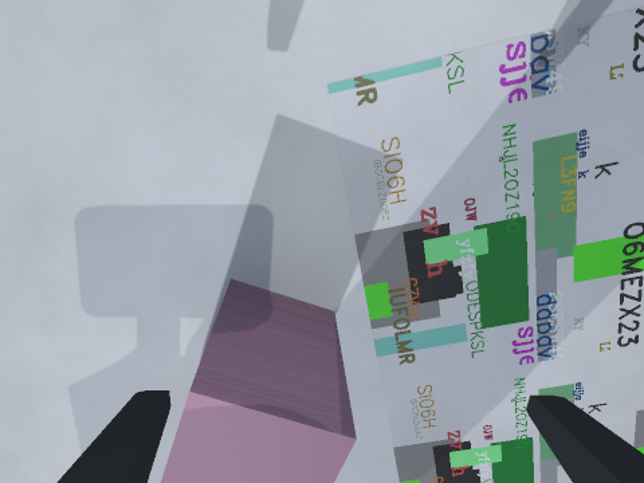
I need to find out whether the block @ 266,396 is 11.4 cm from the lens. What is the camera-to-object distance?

Around 10.9 cm.

